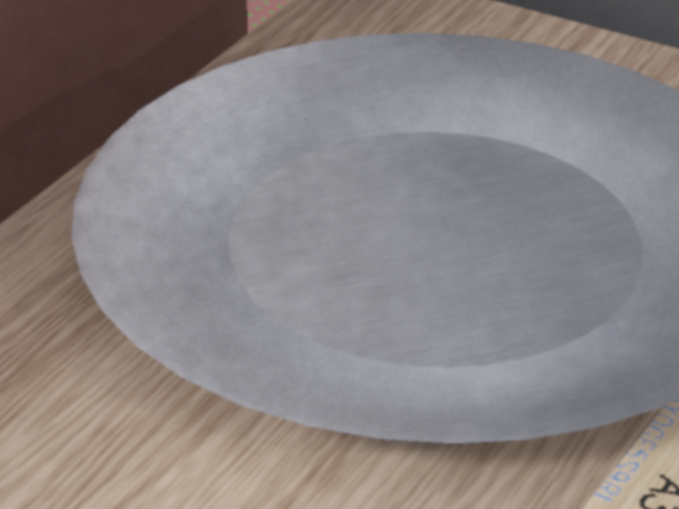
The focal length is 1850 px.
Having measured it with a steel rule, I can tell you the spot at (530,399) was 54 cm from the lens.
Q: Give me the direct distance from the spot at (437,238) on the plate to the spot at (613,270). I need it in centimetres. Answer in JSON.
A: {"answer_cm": 6}
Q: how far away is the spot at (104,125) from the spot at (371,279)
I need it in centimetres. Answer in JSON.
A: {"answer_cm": 21.9}
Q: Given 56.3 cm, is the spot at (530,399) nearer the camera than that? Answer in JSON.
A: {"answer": true}
